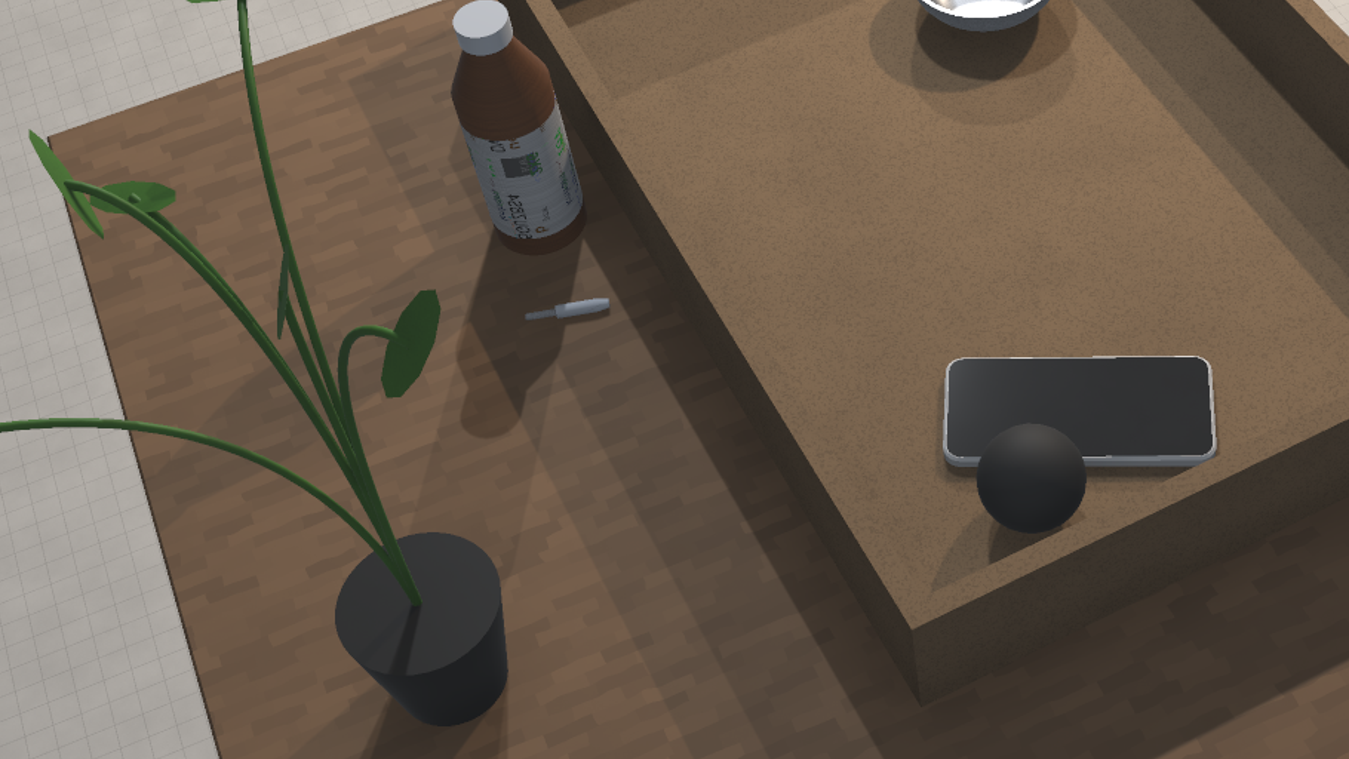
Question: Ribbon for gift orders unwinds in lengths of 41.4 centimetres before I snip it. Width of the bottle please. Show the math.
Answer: Distance ~ 117.8 cm
Endpoints: (466, 142), (559, 112)
Span in the image = sqrt((559 - 466)**2 + (142 - 112)**2) = 98 px
Focal length ~ 2100 px
Real span = distance * span in the image / focal length = 117.8 * 98 / 2100 = 5.5 cm
